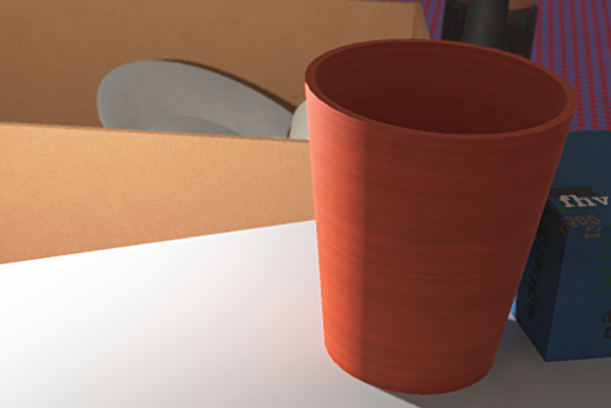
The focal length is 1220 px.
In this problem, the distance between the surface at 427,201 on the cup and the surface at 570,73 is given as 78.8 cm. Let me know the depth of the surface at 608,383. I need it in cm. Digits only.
29.8

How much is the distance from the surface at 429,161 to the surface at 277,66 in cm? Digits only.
51.6

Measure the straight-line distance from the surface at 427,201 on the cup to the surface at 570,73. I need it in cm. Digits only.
78.8

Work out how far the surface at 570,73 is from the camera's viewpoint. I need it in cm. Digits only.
101.4

